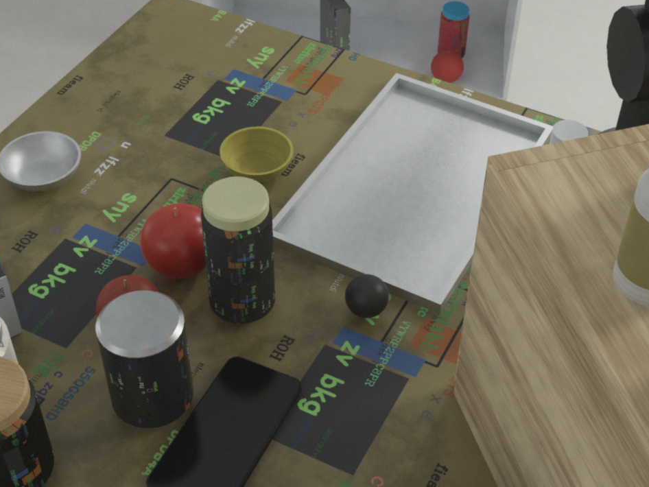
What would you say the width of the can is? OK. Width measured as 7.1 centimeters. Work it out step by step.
Real size: about 7.1 cm (given)
There's nothing to calculate: the width is 7.1 cm.
